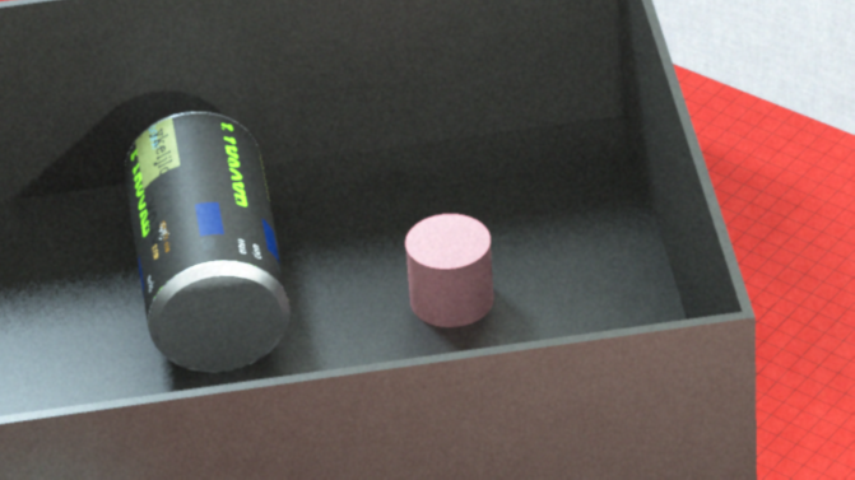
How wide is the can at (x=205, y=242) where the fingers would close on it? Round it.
approximately 7 cm
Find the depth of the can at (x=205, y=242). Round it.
approximately 200 cm
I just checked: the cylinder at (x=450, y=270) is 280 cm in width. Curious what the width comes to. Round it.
280 cm can't be right. It looks like about 4 cm.
